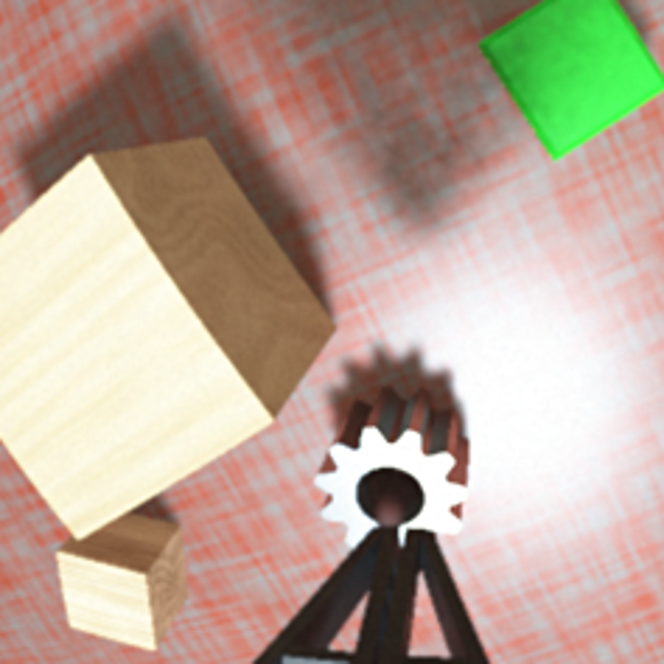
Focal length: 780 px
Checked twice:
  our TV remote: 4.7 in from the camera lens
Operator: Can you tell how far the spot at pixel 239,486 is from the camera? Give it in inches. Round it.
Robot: 7
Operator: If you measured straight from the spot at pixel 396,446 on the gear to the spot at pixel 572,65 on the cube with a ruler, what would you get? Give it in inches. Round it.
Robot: 3
